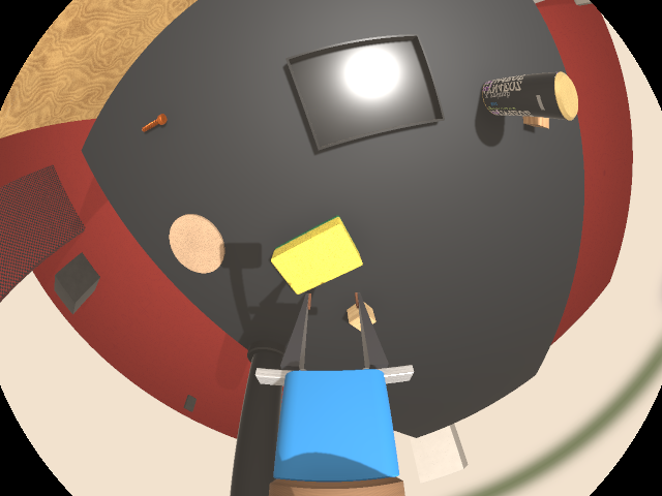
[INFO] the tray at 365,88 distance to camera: 208 mm
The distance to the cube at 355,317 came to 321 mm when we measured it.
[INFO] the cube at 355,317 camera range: 321 mm
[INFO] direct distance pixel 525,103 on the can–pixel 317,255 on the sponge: 305 mm
